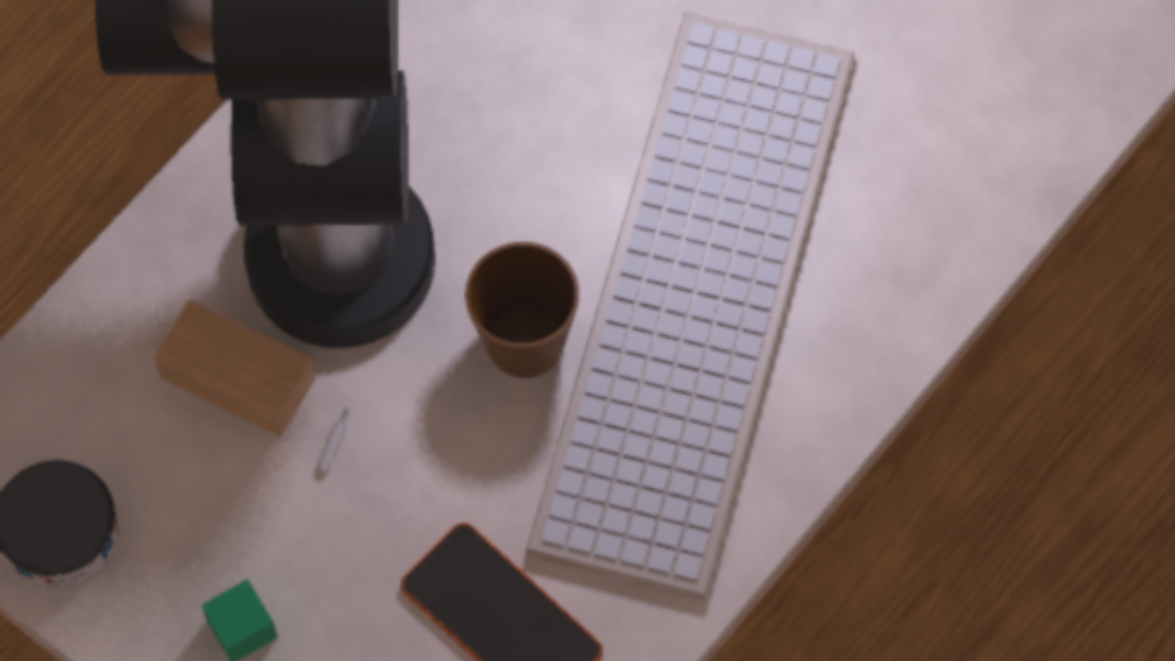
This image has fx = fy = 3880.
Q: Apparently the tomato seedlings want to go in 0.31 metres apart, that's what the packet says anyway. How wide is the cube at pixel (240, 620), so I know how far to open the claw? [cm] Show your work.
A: Distance ≈ 265.1 cm
Endpoints: (214, 635), (263, 607)
Size in pixels = √((263 - 214)² + (635 - 607)²) = 56 px
Actual size = distance · size in pixels / focal length = 265.1 · 56 / 3880 = 3.8 cm
